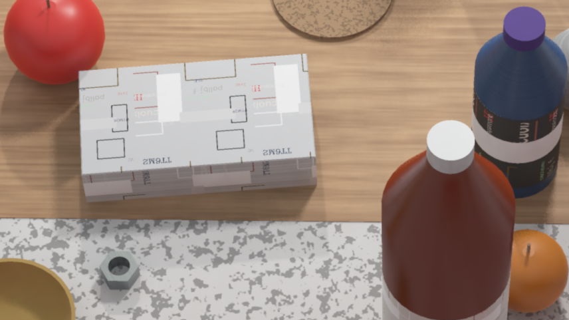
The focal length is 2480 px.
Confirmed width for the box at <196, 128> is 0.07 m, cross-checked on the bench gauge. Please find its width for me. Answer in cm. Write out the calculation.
Actual size ≈ 7.0 cm (as stated)
No estimate is needed, so the answer is 7.0 cm.
